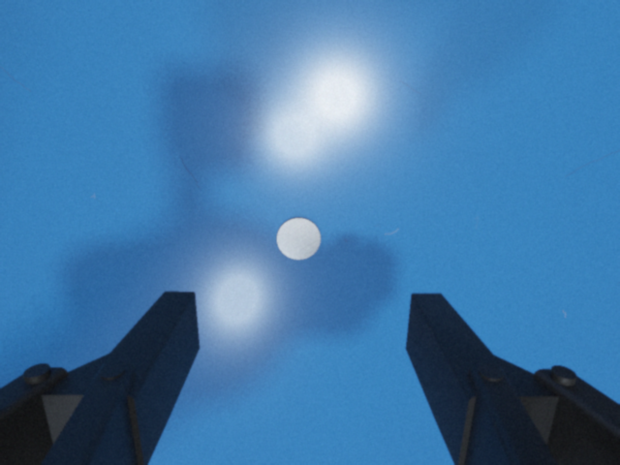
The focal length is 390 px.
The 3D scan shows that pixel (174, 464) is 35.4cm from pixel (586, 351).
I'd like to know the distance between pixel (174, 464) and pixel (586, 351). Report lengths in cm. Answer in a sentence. You said it's 35.4cm.
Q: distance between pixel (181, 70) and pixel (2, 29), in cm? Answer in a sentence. It comes to 10.5cm.
